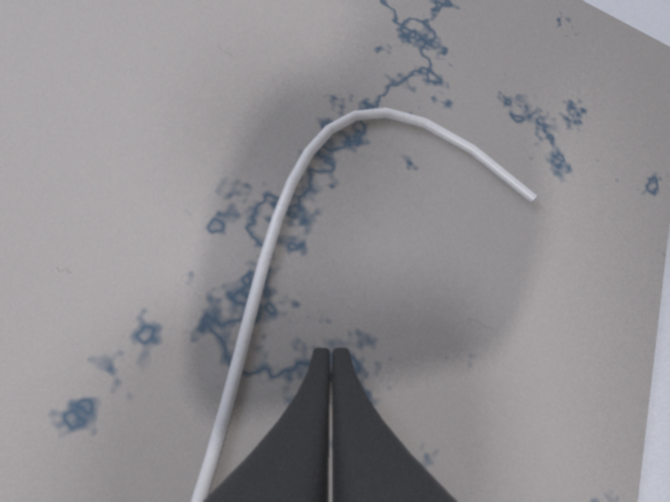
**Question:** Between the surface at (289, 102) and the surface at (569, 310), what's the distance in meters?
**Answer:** About 0.115 m.

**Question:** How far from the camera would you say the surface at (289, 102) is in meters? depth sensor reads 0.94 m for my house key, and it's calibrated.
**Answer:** Roughly 0.146 m.

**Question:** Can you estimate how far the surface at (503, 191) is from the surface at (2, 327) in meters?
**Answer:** Estimated: 0.153 m.

